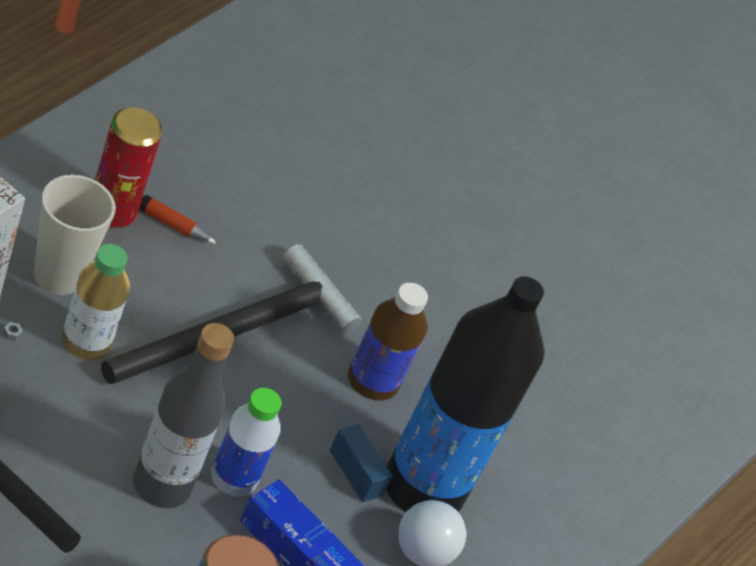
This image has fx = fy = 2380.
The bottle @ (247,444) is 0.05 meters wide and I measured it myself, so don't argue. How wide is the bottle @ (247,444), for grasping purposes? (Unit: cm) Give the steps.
Actual size ≈ 5.0 cm (as stated)
So the width is 5.0 cm.
